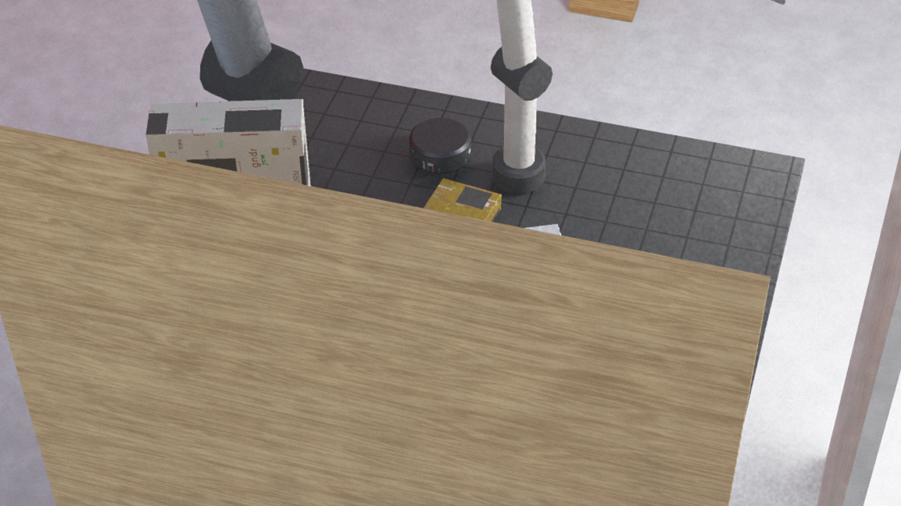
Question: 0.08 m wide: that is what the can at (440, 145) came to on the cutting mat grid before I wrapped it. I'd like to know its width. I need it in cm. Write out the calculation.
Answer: Real size = 8.0 cm, as given
Answer: 8.0 cm
